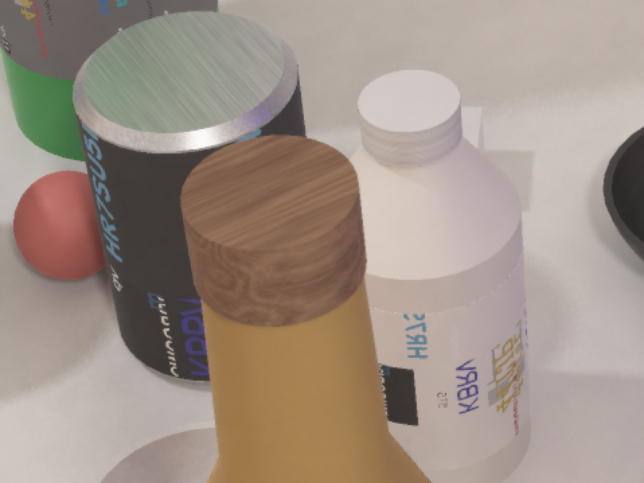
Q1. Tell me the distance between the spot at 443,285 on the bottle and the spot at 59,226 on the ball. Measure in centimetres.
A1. ~19 cm

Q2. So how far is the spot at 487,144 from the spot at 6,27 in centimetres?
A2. ~19 cm

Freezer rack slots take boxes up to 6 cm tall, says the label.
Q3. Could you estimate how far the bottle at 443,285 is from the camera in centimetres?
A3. 66 cm from the camera.

